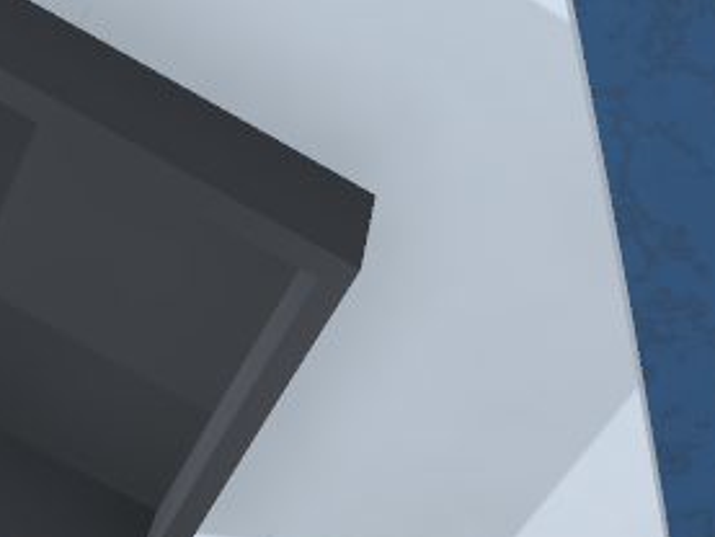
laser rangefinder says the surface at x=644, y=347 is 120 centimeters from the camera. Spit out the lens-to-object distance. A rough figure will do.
120 centimeters
